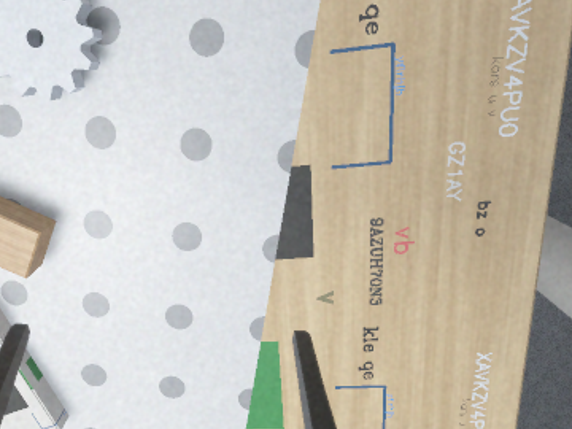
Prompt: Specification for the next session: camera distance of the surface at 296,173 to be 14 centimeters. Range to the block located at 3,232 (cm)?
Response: 23.3

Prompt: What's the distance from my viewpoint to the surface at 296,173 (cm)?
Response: 25.7

